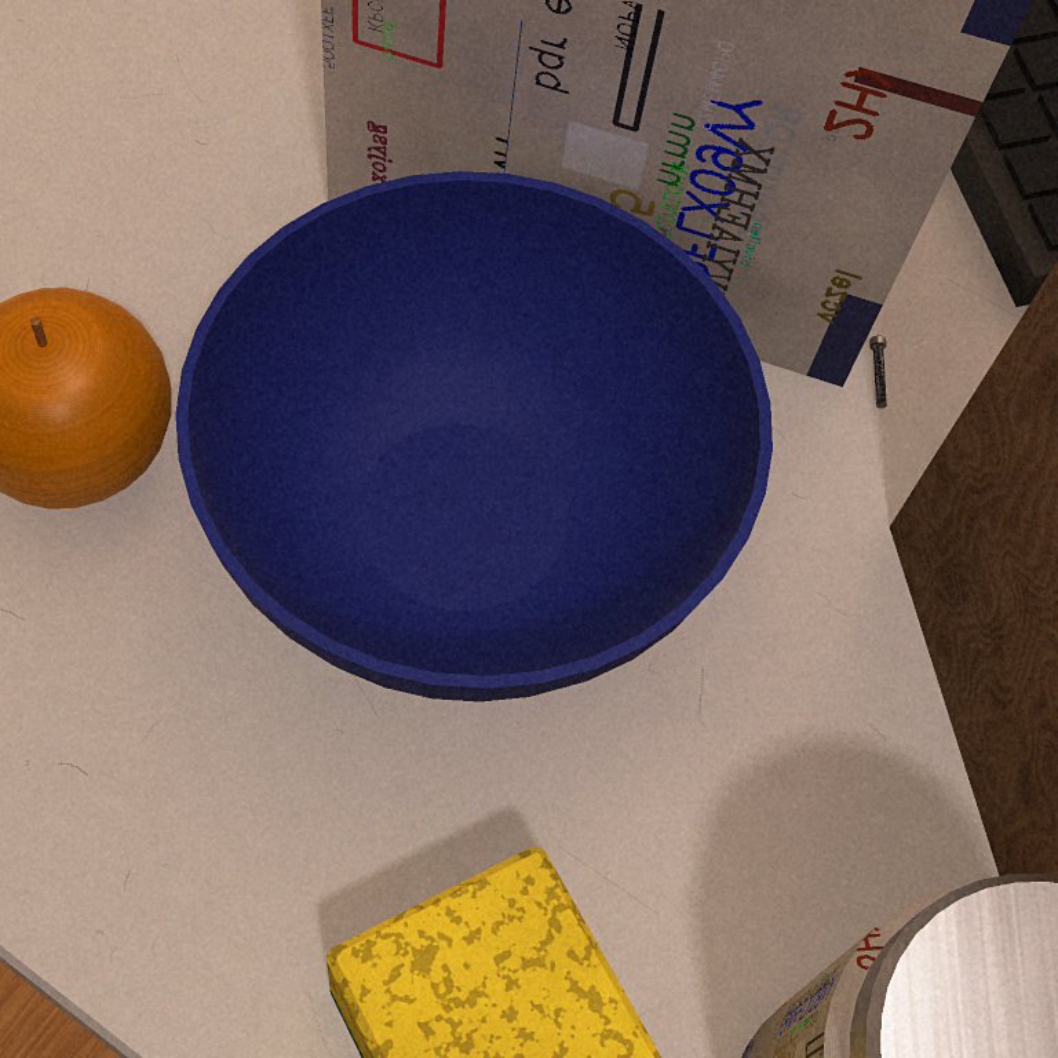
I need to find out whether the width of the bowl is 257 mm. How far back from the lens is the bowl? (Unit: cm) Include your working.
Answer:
Real size ≈ 14.5 cm
Edges: (274, 233), (671, 631)
Apparent size = sqrt((671 - 274)^2 + (631 - 233)^2) = 562 px
Focal length ≈ 1660 px
Depth = focal length * real size / apparent size = 1660 * 14.5 / 562 = 42.8 cm
